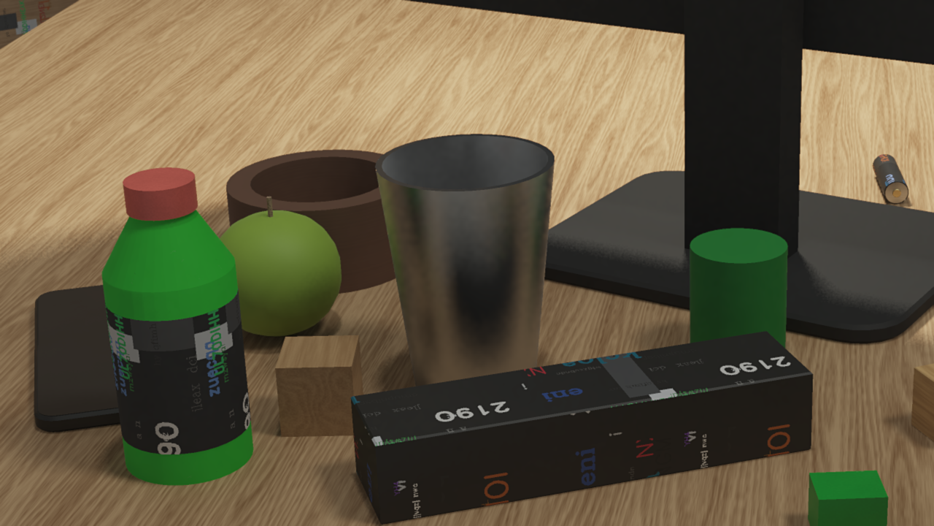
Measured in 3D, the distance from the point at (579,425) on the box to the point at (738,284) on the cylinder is 5.3 in.
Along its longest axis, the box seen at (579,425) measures 7.7 in.
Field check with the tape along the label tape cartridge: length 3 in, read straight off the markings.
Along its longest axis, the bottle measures 5.3 in.
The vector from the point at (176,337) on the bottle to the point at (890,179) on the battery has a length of 19.1 in.
